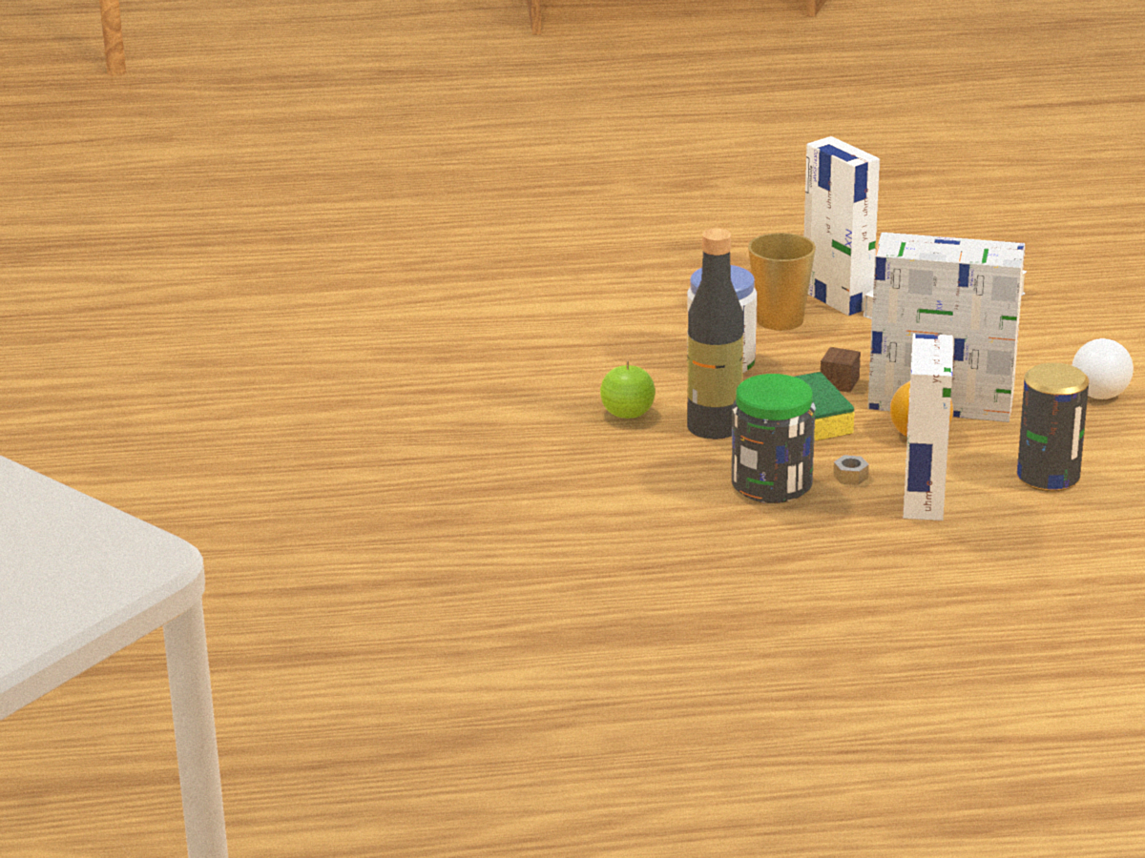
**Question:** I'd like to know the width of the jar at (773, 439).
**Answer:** 0.08m

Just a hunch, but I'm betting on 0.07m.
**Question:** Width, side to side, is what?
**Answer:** 0.08m

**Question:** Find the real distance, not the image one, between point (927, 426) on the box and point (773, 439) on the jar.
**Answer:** 0.16m

